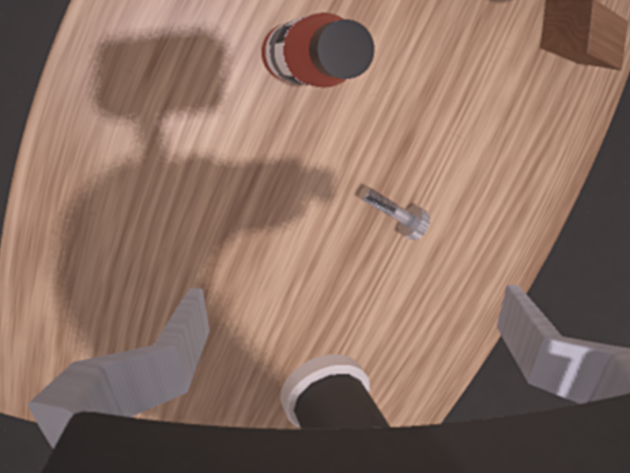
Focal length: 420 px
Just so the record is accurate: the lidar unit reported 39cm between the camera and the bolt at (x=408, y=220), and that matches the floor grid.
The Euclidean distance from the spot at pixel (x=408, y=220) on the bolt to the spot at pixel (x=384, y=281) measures 8.2cm.
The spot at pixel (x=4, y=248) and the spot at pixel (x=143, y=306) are 13.9cm apart.
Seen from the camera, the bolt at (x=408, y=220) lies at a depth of 39cm.
